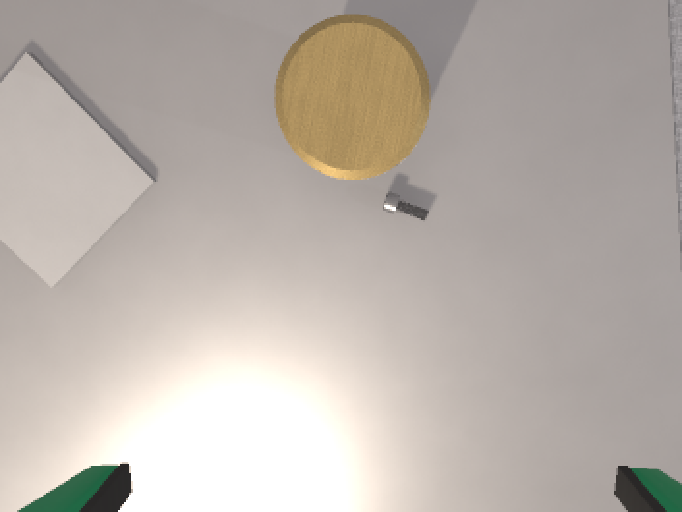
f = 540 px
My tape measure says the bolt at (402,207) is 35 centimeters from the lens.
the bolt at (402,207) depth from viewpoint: 35 centimeters.
